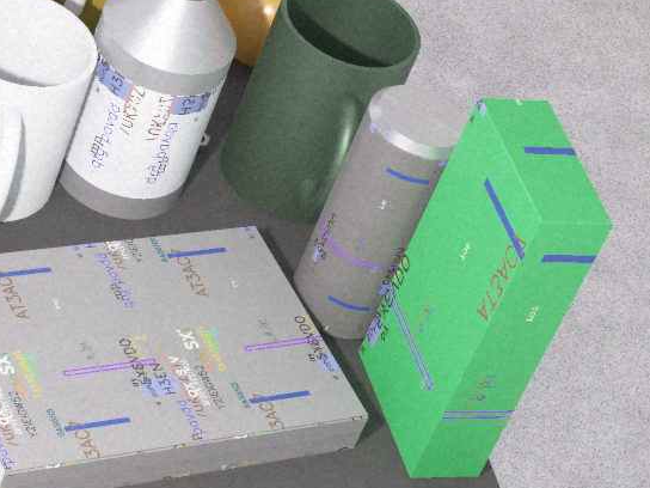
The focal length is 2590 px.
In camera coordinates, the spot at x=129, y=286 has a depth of 127 cm.
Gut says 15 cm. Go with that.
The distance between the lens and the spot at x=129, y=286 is 127 cm.
